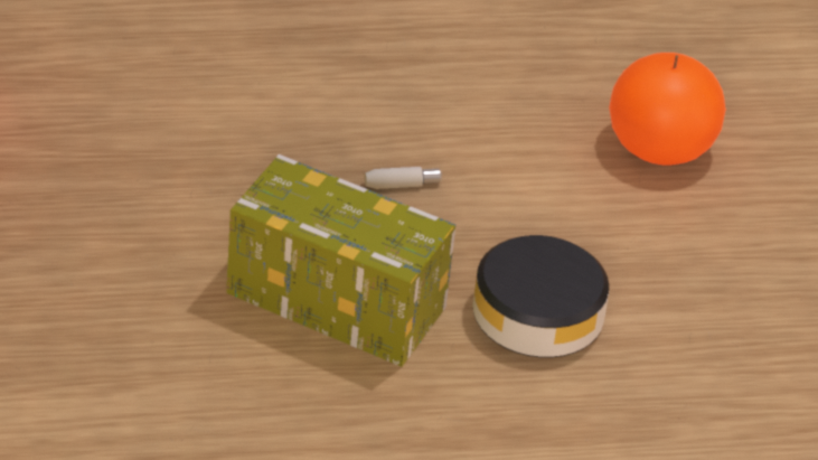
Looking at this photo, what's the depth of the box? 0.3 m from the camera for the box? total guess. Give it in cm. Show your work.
Actual span: about 15.1 cm
Endpoints: (229, 216), (445, 302)
Span in pixels = sqrt((445 - 229)^2 + (302 - 216)^2) = 232 px
Focal length: about 2620 px
Depth = focal length * actual span / span in pixels = 2620 * 15.1 / 232 = 170.5 cm
